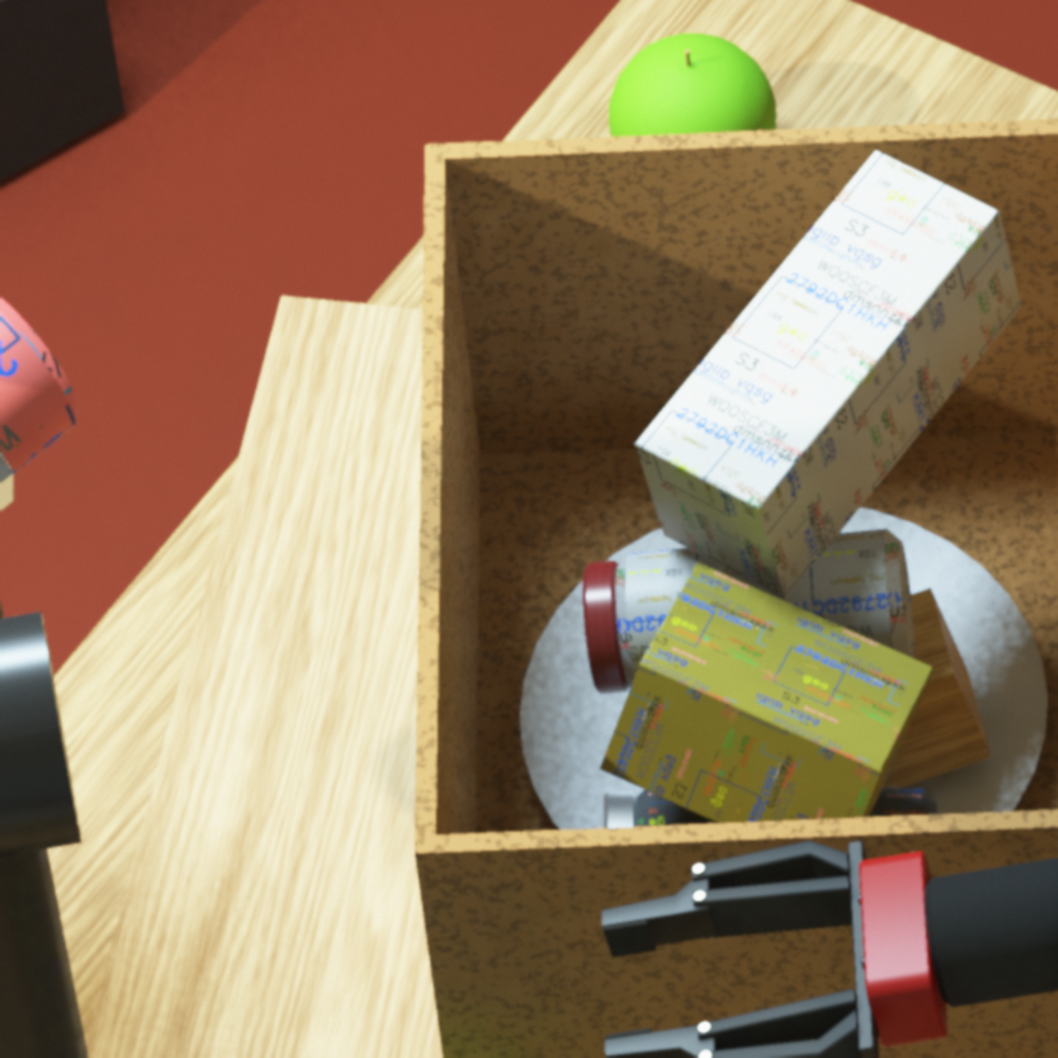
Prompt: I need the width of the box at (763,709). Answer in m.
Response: 0.12 m

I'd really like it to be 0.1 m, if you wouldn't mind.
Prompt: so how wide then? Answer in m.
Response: 0.12 m

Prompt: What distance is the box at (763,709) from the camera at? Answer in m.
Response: 3.5 m

